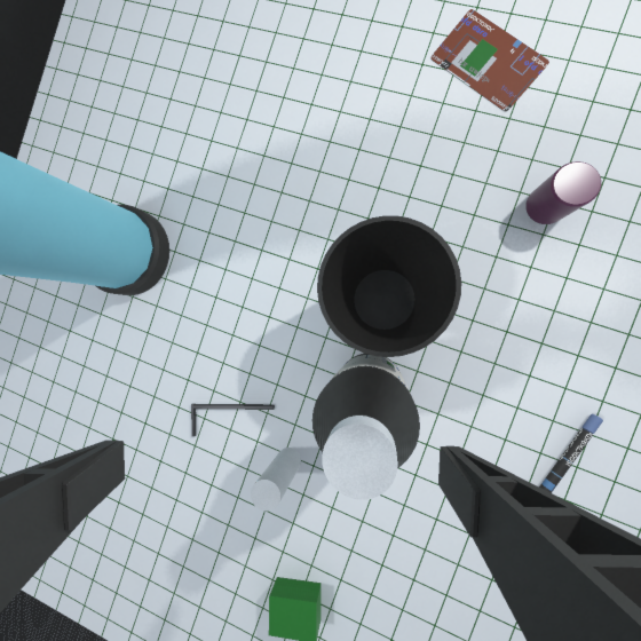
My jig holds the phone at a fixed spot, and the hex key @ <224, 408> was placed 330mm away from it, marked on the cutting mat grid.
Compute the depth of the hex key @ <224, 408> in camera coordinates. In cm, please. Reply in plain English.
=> Using the given value, 33 centimeters.
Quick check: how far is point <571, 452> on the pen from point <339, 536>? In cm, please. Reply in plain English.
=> I get 20.9 centimeters.
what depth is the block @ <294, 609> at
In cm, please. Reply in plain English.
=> The depth is 29.6 centimeters.
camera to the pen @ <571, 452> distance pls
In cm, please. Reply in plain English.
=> The camera is 27.6 centimeters from the pen @ <571, 452>.
